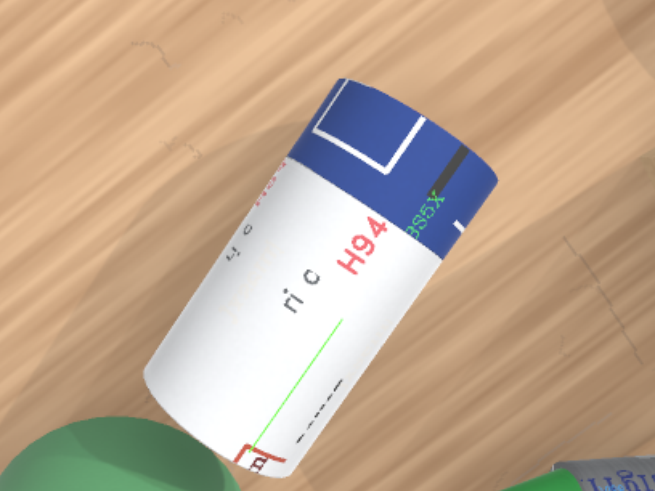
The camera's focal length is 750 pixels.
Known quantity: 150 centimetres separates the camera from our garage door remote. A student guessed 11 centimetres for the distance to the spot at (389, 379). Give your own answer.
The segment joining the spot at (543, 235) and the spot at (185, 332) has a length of 6 centimetres.
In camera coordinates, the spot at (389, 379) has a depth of 13 centimetres.
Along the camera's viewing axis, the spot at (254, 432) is 10 centimetres out.
